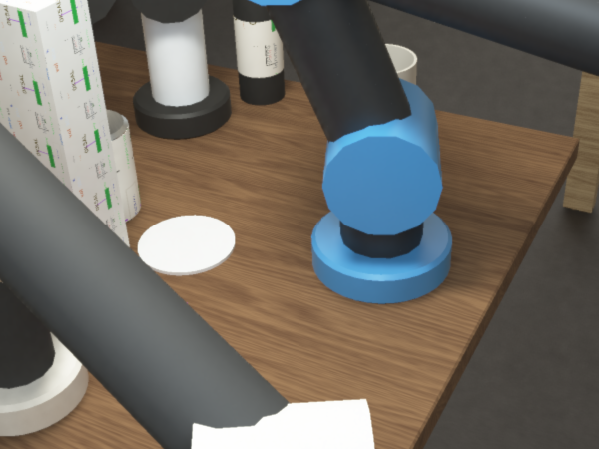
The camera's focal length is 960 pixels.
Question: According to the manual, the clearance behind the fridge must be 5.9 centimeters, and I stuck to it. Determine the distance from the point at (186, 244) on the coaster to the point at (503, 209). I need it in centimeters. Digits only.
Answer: 34.1

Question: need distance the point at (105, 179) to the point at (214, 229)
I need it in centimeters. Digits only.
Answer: 15.1

